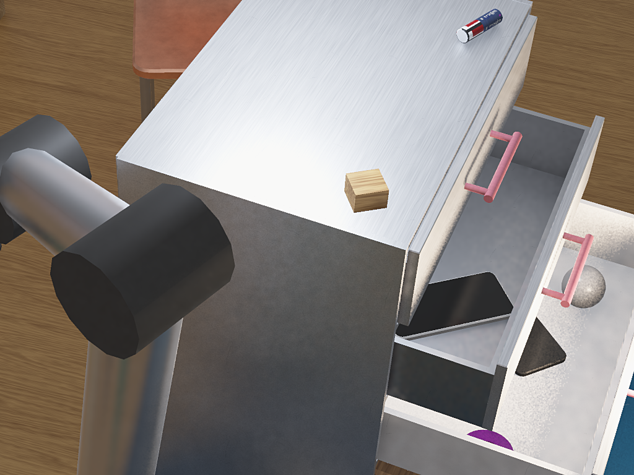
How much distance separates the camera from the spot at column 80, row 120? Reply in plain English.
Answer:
I'd say 12.4 feet.
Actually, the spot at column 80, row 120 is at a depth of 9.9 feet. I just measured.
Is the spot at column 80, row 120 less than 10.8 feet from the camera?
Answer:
Yes.
